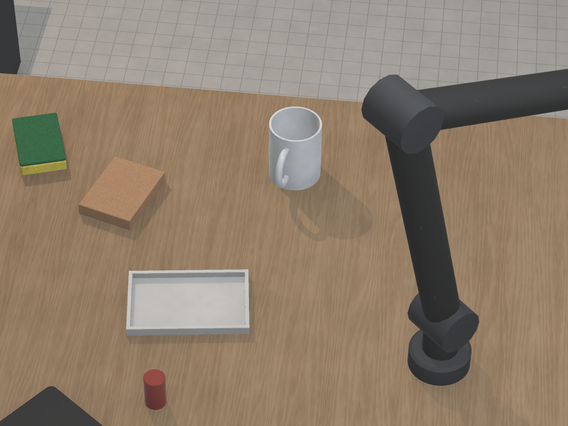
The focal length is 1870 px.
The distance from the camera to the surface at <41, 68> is 14.6 feet.
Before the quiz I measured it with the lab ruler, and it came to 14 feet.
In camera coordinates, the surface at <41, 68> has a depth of 14 feet.
